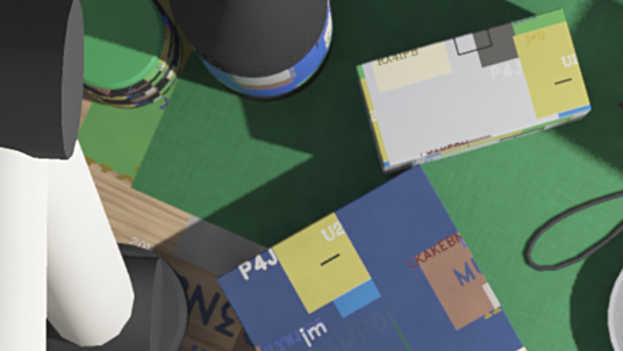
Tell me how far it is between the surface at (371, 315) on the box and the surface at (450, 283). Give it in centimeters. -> 5.4 centimeters
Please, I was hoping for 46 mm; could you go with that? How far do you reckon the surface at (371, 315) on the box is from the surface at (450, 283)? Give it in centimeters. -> 5.4 centimeters
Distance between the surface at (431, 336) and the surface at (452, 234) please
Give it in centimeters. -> 6.6 centimeters
